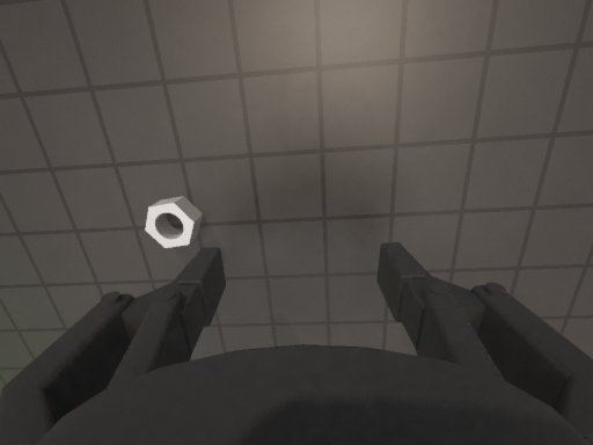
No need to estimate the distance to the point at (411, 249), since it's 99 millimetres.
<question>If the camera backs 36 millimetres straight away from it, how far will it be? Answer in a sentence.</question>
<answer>That would be 135 millimetres.</answer>
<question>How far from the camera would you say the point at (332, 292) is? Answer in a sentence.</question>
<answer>The point at (332, 292) sits 108 millimetres from the camera.</answer>
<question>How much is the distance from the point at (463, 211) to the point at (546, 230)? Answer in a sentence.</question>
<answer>The vector from the point at (463, 211) to the point at (546, 230) has a length of 30 millimetres.</answer>
